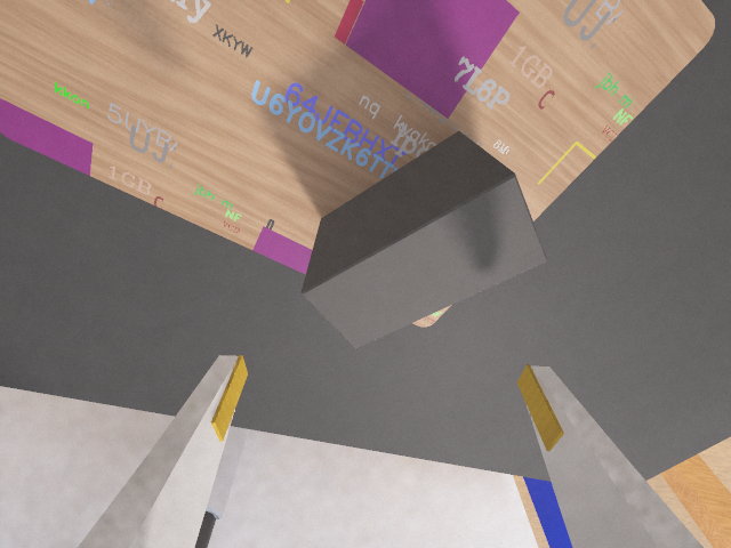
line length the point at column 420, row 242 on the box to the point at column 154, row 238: 18.7 centimeters
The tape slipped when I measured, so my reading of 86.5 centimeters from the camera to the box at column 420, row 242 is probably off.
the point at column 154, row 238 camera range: 21.2 centimeters
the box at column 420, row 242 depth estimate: 12.3 centimeters
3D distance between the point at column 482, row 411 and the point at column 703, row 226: 23.7 centimeters
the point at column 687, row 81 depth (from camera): 16.2 centimeters
